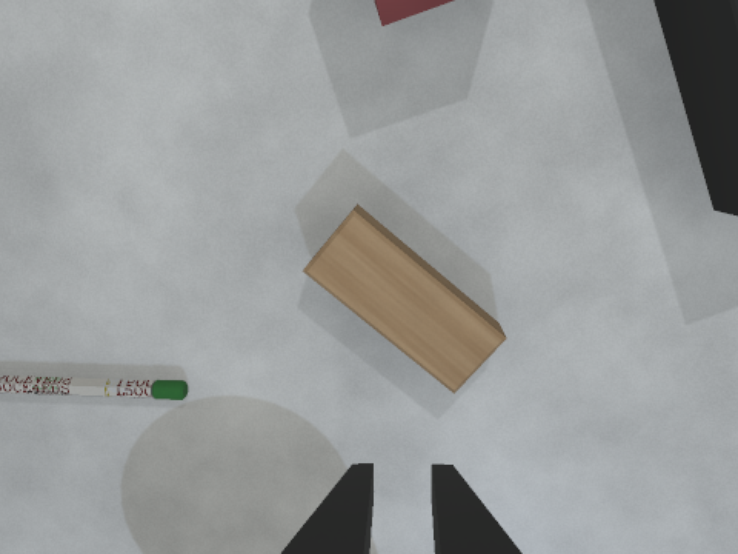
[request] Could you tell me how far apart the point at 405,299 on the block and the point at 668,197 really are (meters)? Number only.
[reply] 0.1
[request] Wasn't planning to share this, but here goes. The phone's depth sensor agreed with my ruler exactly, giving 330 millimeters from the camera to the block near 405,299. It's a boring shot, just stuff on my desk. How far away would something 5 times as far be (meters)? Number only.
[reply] 1.65
